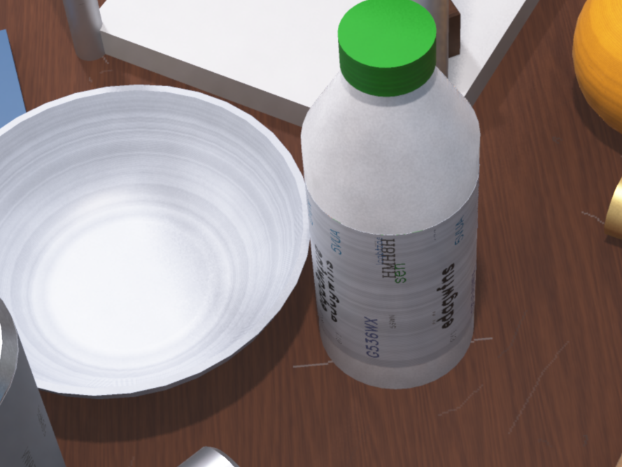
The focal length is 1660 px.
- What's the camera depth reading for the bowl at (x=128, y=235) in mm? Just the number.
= 658
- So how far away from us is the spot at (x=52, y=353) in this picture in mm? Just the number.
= 623
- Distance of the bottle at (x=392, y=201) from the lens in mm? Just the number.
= 525
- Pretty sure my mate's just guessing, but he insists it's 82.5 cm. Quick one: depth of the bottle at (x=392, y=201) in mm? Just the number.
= 525
